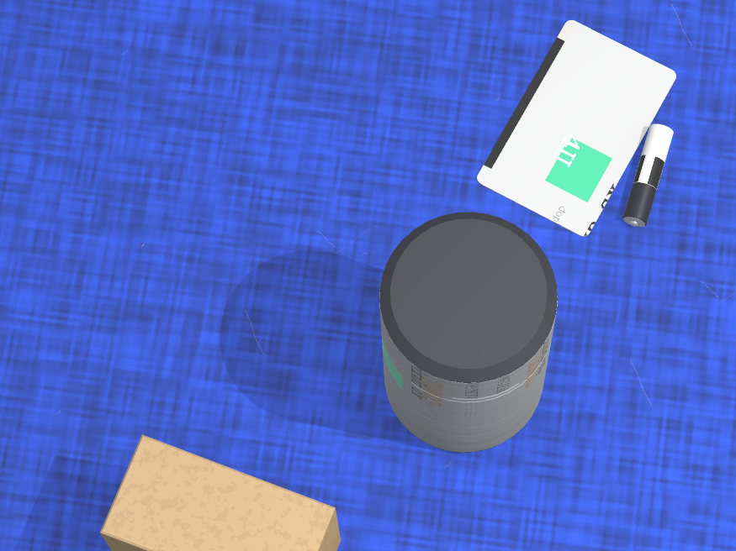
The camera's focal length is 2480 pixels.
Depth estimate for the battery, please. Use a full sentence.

Seen from the camera, the battery lies at a depth of 104.6 centimeters.

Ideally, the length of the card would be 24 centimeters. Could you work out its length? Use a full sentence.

The span of the card along its longest direction is 8.5 centimeters.

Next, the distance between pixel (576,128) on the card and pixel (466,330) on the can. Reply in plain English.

Straight-line distance, pixel (576,128) on the card to pixel (466,330) on the can: 18.1 centimeters.

